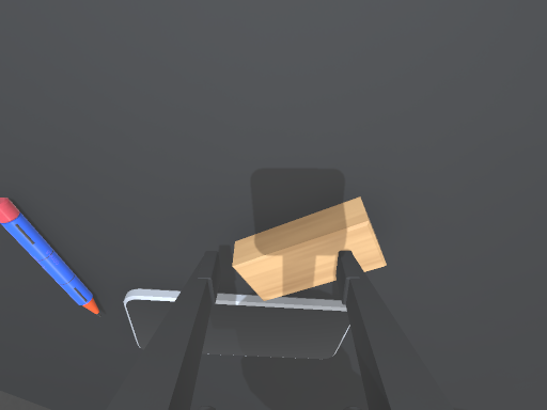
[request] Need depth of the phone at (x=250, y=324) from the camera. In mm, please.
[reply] Around 219 mm
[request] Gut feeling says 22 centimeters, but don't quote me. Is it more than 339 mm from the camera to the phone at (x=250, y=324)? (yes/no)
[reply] No
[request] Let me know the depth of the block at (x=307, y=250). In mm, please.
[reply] Around 153 mm
